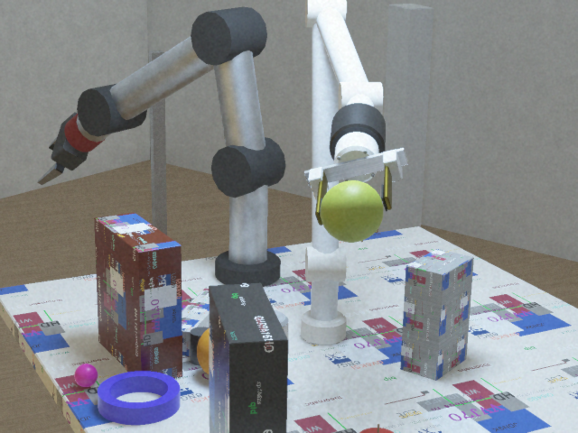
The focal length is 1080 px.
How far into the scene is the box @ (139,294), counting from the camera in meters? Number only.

1.43

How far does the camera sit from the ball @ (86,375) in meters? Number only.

1.45

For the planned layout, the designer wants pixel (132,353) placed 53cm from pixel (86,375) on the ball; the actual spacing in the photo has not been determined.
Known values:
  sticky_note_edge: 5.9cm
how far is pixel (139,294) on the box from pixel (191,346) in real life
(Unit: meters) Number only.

0.15

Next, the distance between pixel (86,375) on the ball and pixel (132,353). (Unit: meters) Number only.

0.07

